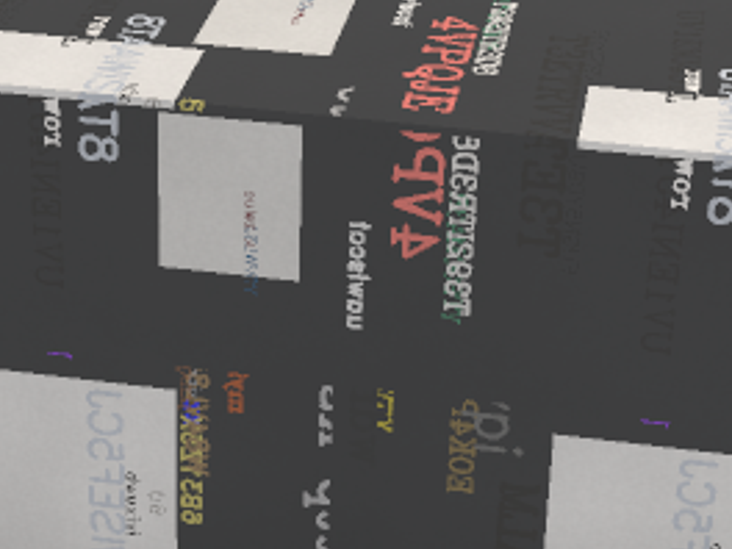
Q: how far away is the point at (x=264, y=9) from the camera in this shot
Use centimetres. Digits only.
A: 32.3
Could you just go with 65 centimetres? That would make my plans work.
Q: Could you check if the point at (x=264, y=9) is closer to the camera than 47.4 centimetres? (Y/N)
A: Y
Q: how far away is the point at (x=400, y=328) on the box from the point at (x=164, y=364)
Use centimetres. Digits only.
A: 3.3
